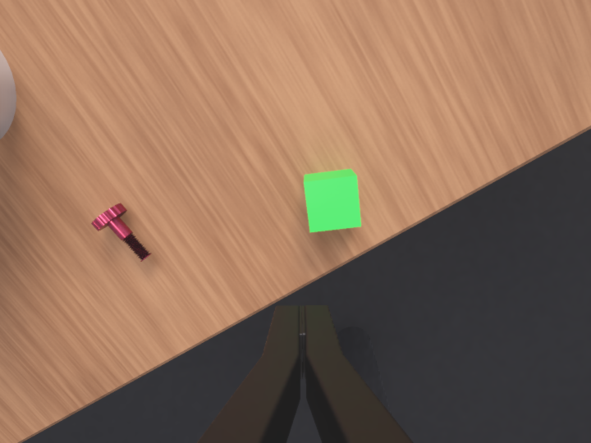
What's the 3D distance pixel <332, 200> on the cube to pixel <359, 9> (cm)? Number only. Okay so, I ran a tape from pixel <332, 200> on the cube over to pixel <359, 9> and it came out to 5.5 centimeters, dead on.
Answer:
5.5
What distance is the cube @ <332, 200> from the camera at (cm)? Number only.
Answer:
10.2
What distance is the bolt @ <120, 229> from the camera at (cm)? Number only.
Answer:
11.5
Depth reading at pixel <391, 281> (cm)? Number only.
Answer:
63.6
